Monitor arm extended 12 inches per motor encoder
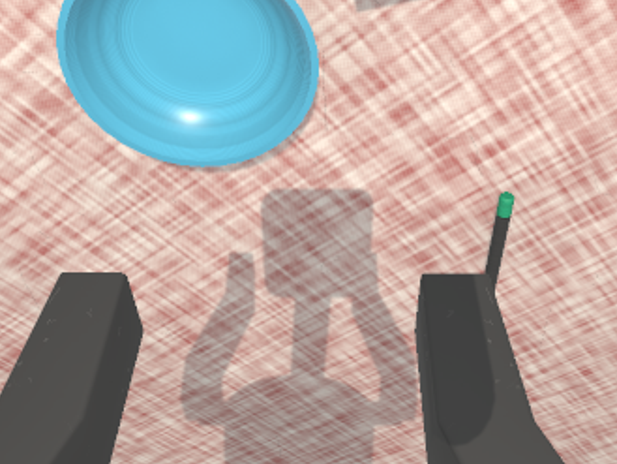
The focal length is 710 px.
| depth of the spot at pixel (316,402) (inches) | 19 |
